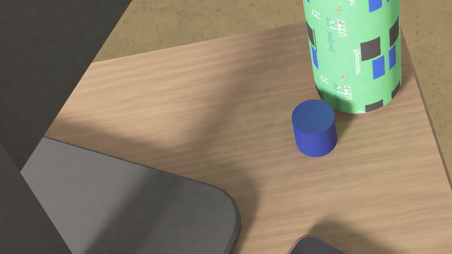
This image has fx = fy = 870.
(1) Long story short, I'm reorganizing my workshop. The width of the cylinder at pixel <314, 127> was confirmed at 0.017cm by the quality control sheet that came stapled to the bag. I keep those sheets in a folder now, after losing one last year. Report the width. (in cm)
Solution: I think there's been a mix-up: it looks like 2.4cm, not 0.017cm.
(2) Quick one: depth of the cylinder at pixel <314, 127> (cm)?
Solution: Approximately 49.3cm.
